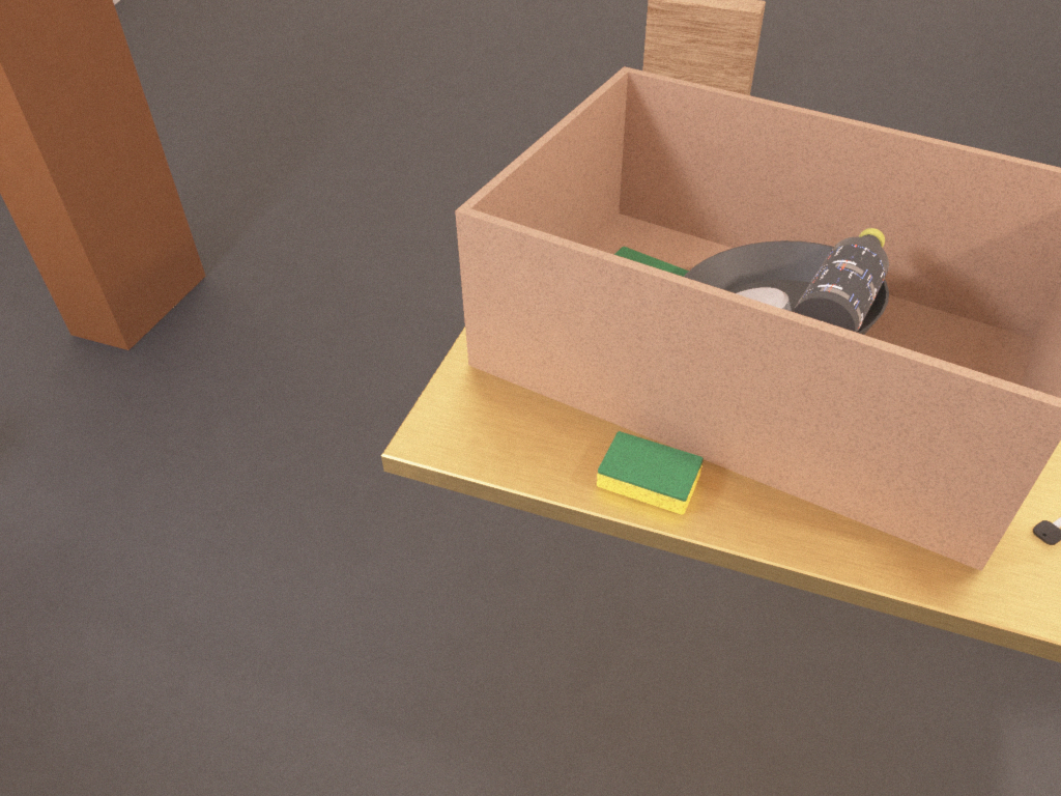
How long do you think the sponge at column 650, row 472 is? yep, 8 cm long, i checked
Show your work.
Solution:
Real size ≈ 8.0 cm (given)
Answer: 8.0 cm
